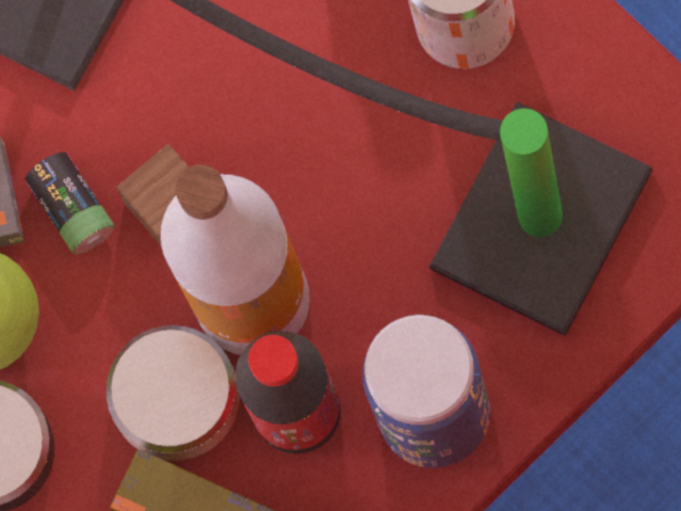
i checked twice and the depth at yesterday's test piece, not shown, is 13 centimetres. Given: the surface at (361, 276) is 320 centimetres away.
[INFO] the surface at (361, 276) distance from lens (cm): 320
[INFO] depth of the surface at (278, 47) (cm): 310
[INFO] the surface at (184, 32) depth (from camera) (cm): 325
